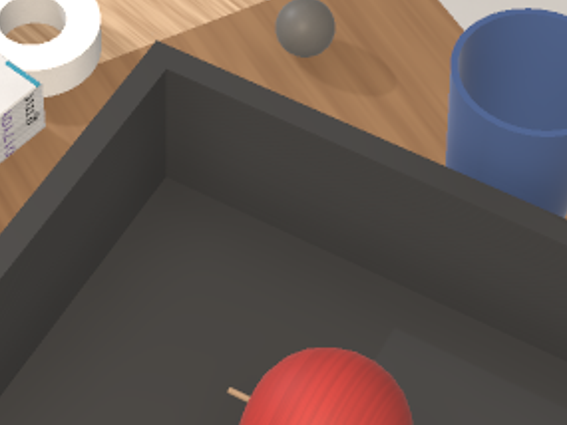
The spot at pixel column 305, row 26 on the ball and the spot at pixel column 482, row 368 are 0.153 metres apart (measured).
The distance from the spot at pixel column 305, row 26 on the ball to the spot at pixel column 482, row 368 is 0.153 metres.
